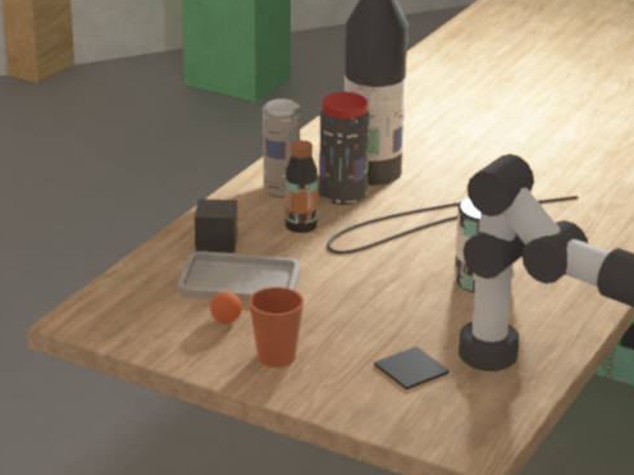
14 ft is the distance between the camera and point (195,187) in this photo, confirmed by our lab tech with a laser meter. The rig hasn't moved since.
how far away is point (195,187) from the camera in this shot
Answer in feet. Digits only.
14

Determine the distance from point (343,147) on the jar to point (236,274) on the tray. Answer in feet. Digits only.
0.8

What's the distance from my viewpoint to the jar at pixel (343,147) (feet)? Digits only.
7.2

